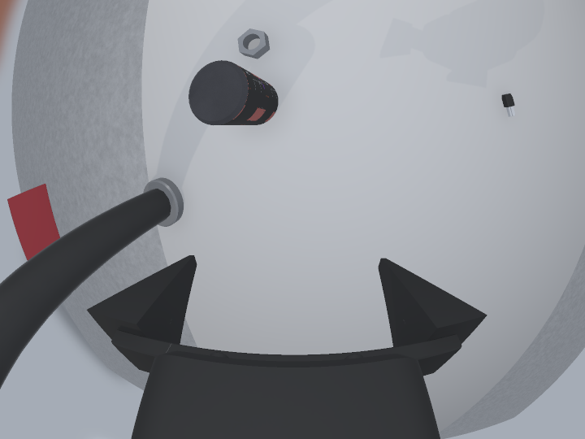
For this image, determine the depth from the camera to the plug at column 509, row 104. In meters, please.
0.207
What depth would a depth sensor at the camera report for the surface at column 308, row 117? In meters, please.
0.295
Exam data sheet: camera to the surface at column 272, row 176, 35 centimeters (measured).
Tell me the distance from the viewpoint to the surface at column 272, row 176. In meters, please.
0.35
